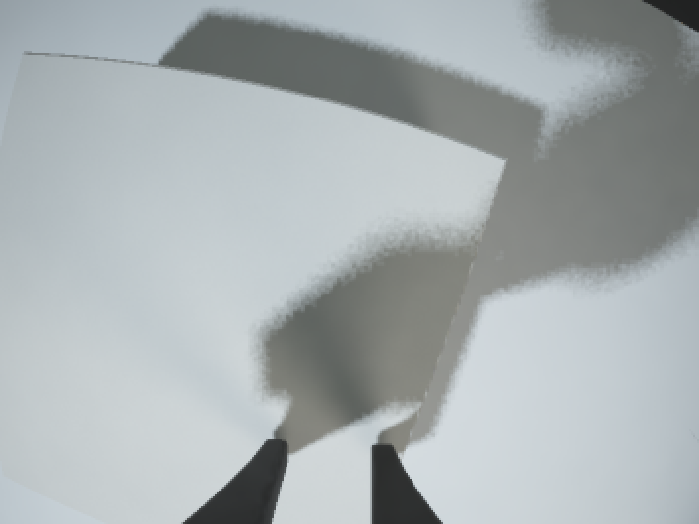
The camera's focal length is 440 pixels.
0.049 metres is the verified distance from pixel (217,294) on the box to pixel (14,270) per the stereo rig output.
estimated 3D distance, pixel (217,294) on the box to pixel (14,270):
0.049 metres
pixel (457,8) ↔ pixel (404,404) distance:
0.115 metres
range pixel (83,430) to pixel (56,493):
0.027 metres
